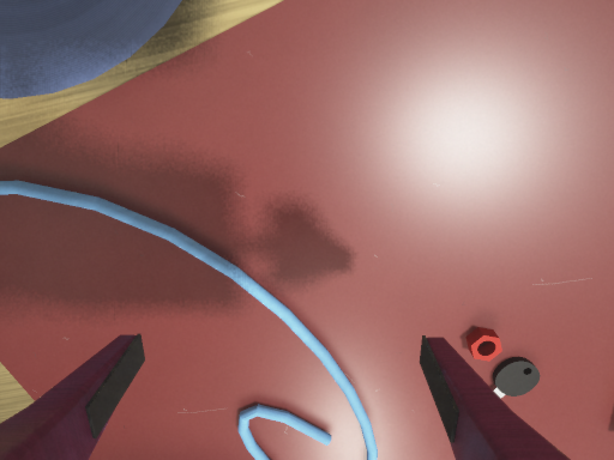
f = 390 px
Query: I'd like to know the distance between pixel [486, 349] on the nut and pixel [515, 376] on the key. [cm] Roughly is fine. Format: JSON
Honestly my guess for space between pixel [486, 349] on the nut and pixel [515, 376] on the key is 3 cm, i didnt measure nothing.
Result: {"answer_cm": 2}
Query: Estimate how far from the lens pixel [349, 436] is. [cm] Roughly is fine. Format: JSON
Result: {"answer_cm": 21}
